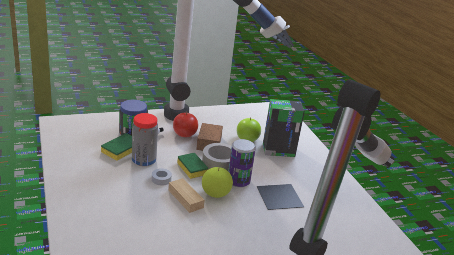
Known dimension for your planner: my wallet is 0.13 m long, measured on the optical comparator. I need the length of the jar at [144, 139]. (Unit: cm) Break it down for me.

Distance from the camera ≈ 148.9 cm
Endpoints: (144, 166), (145, 113)
Size in the image = √((145 - 144)² + (166 - 113)²) = 53 px
Focal length ≈ 530 px
True size = distance from the camera · size in the image / focal length = 148.9 · 53 / 530 = 14.9 cm
